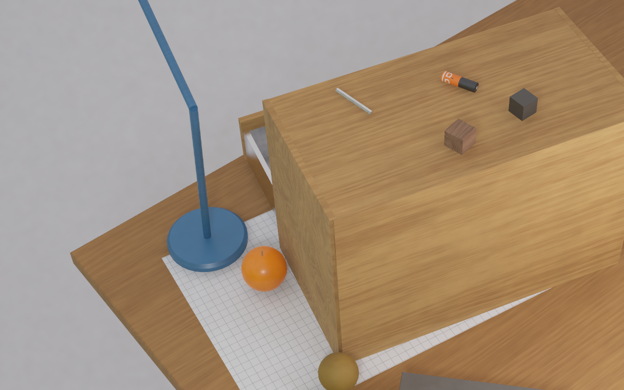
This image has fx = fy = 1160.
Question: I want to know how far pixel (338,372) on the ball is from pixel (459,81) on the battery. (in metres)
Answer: 0.42

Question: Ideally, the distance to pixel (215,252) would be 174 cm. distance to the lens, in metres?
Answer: 1.77

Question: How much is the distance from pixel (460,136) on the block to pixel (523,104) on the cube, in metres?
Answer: 0.1

